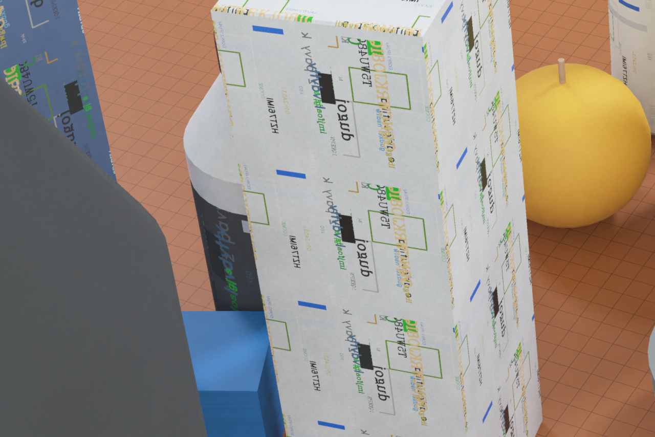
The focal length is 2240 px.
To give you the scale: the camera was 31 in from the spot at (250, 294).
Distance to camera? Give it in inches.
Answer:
31 in.
